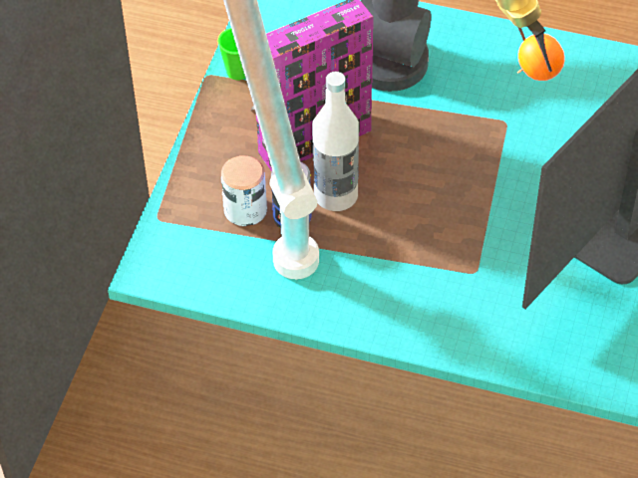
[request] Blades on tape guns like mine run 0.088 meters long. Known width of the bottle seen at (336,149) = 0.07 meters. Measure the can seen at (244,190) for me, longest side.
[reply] 0.12 meters
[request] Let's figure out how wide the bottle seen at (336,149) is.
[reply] 0.07 meters
